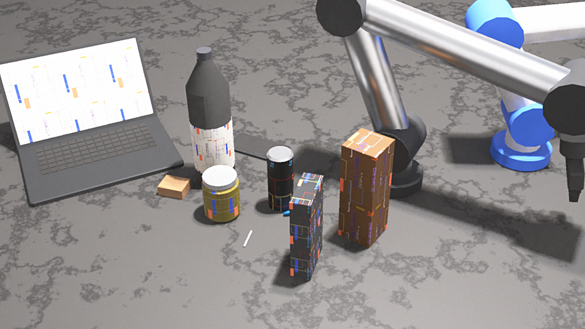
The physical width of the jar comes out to 0.07 m.
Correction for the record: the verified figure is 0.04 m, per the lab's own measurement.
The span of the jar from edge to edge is 0.04 m.
